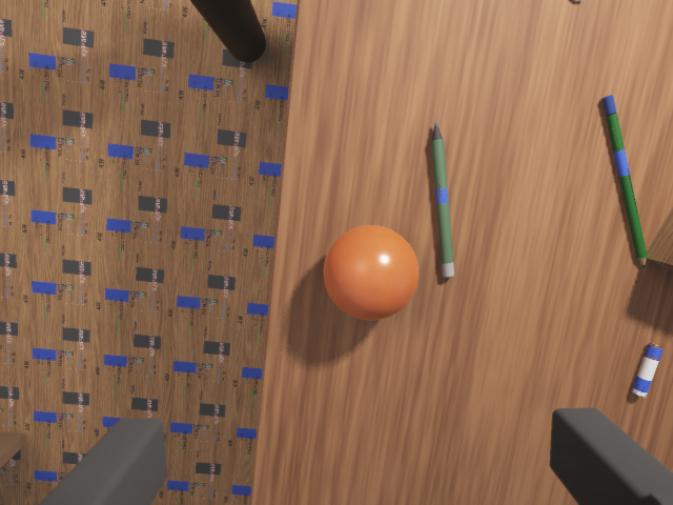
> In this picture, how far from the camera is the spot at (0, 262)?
about 1.076 m
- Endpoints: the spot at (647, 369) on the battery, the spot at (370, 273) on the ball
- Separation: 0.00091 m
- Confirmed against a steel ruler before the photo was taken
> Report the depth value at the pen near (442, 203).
about 0.322 m
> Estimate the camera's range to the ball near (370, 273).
about 0.272 m
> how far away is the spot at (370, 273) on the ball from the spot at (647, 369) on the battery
I think there's been a mix-up: it looks like 0.262 m, not 0.00091 m.
